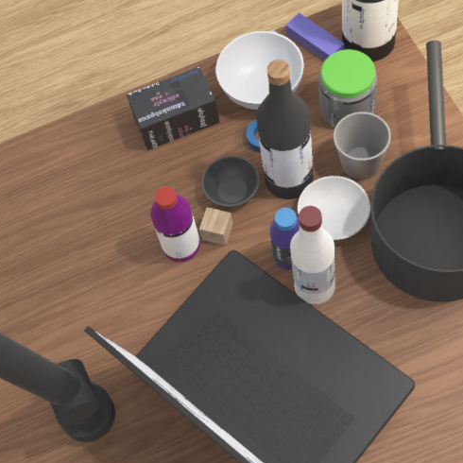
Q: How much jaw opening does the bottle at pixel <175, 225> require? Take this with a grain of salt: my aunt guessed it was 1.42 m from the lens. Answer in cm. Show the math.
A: Distance from the camera ≈ 145.4 cm
Endpoints: (156, 230), (193, 217)
Apparent span = sqrt((193 - 156)^2 + (230 - 217)^2) = 39 px
Focal length ≈ 1000 px
Actual span = distance from the camera * apparent span / focal length = 145.4 * 39 / 1000 = 5.7 cm
